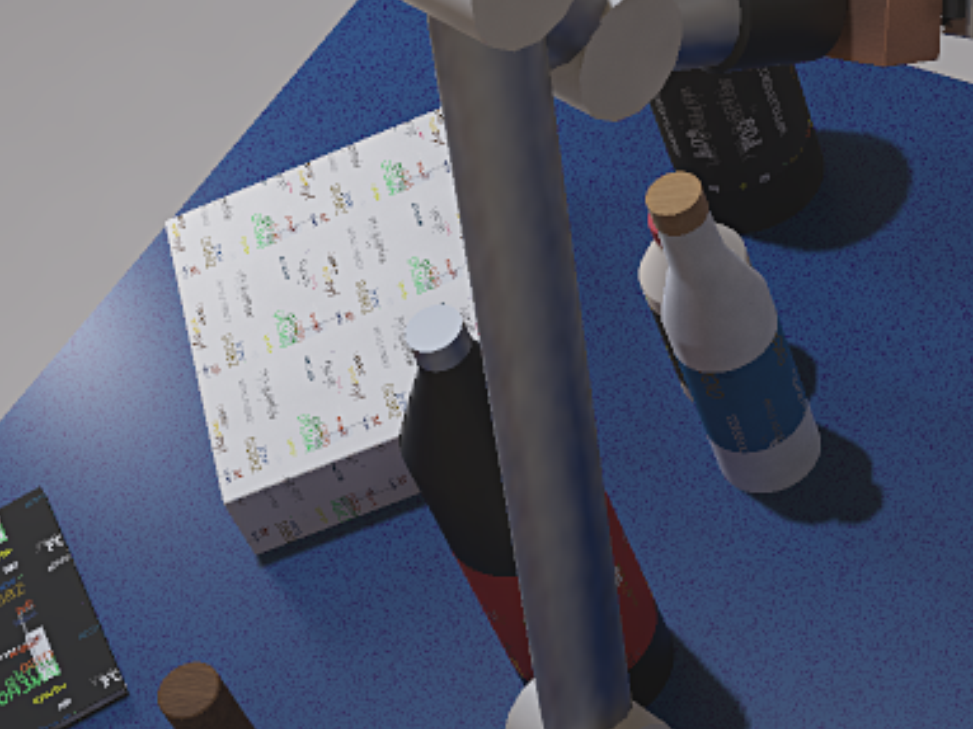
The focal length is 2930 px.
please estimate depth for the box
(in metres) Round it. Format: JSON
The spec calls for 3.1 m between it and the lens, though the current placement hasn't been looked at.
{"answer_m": 1.8}

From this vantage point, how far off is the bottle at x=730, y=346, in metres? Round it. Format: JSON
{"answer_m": 1.6}

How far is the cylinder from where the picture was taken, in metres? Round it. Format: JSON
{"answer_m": 1.7}

